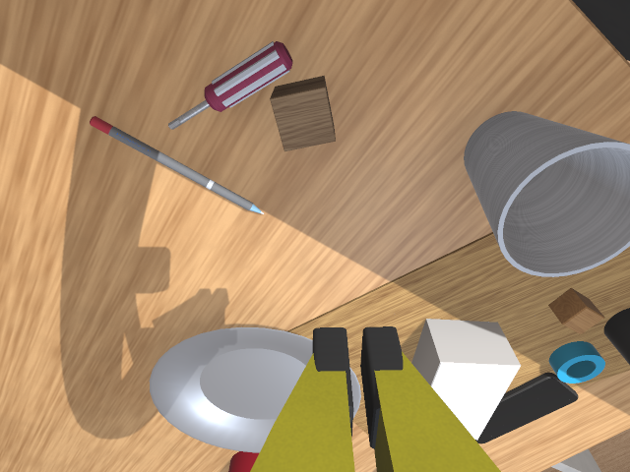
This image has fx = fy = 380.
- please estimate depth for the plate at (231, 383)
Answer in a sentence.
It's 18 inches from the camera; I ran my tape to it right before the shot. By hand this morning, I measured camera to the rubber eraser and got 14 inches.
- No need to estimate: it's 18 inches.
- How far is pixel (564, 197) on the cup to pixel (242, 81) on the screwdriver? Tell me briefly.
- 9.5 inches
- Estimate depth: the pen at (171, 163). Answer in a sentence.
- It's 11.8 inches away.
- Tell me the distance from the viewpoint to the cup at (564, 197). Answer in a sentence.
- That's 10.6 inches.
